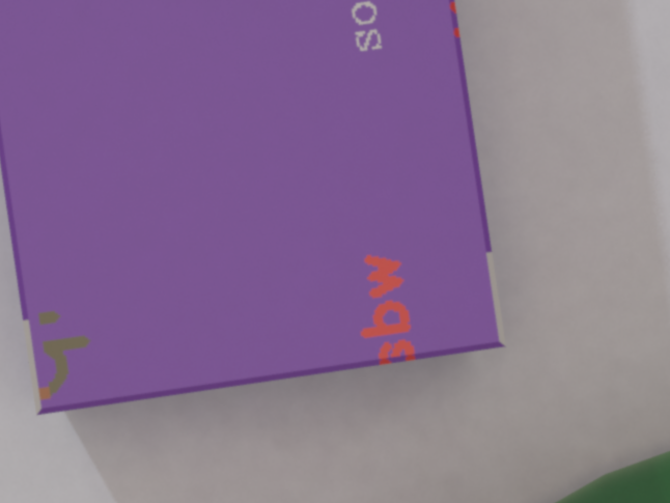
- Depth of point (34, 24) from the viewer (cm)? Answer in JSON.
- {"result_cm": 57.6}
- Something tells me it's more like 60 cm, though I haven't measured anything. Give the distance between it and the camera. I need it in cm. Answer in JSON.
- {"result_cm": 57.6}
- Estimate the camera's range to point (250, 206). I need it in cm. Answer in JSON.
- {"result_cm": 57.7}
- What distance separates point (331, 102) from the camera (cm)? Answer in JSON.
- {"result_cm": 57.7}
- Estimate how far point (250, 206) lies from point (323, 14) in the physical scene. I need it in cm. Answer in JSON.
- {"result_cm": 2.7}
